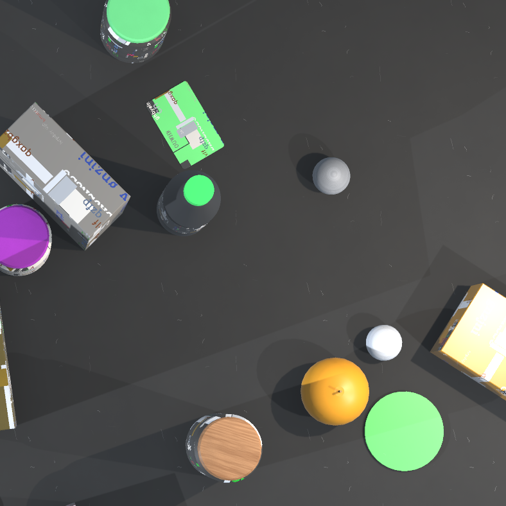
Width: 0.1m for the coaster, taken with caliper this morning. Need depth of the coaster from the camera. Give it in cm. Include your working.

True size = 10.0 cm (given)
Edges: (365, 431), (443, 431)
Size in pixels = 443 - 365 = 78 px
Focal length ~ 2150 px
Depth = focal length * true size / size in pixels = 2150 * 10.0 / 78 = 275.6 cm
